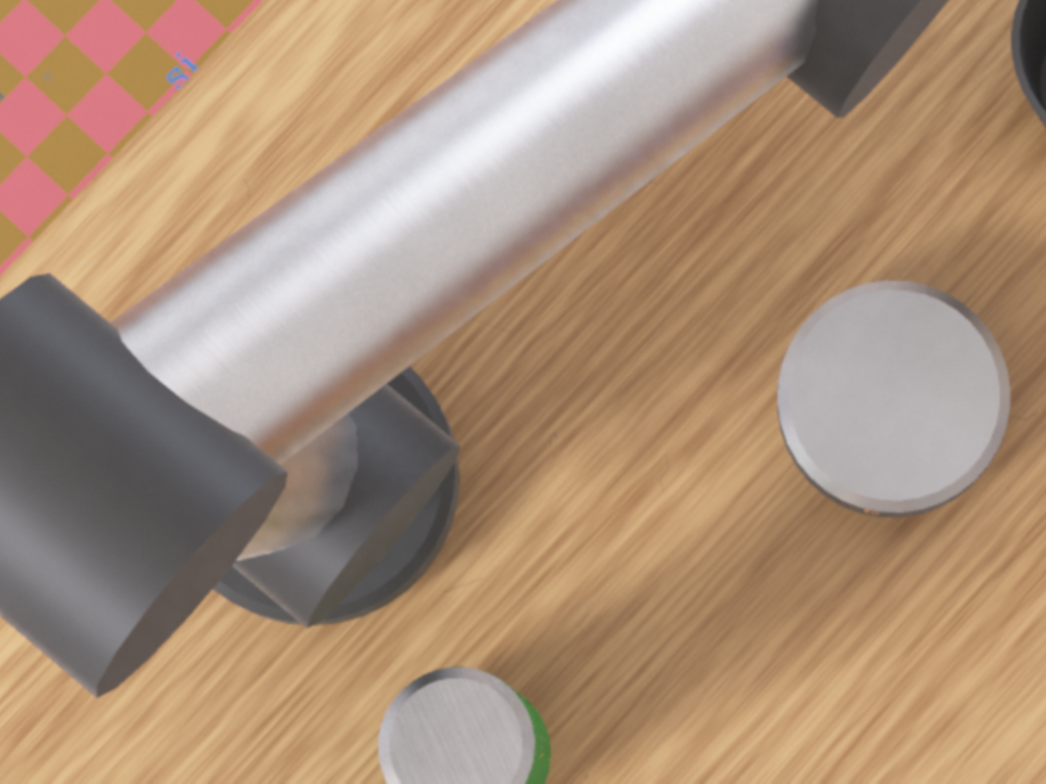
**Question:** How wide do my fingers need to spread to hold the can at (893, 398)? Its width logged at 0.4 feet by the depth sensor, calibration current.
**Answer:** 0.4 feet.

